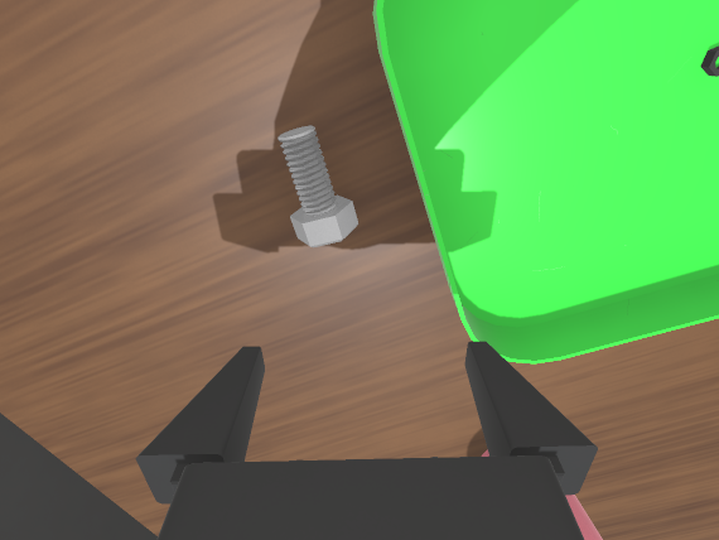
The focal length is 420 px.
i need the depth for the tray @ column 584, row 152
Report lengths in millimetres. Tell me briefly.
It's roughly 185 millimeters from the lens.
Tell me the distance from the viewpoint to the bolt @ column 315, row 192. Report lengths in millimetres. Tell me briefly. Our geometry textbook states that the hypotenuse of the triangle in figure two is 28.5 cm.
It's 176 millimeters away.
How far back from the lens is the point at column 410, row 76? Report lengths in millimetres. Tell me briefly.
The depth is 170 millimeters.
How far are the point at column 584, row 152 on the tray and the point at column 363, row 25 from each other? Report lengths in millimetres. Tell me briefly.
My estimate is 107 millimeters.
